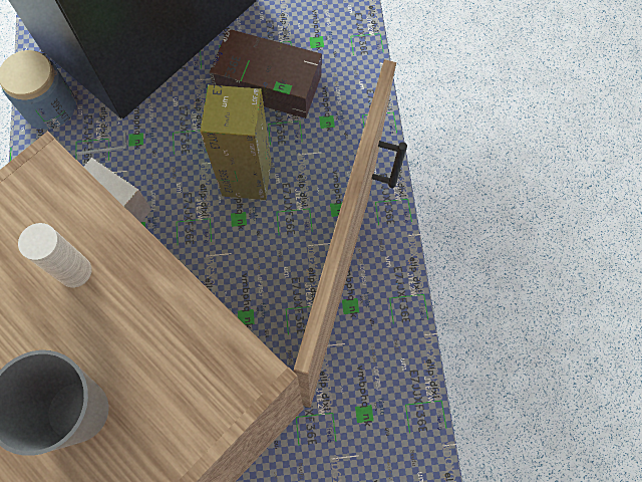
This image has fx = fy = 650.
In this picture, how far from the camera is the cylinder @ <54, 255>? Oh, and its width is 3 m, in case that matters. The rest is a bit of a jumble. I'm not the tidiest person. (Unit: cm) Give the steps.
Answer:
3 m can't be right, so I'll go by the picture.
Physical size ≈ 3.0 cm
Endpoints: (44, 270), (66, 241)
Size in pixels = √((66 − 44)² + (270 − 241)²) = 36 px
Distance = focal length × physical size ÷ size in pixels = 650 × 3.0 ÷ 36 = 54.2 cm
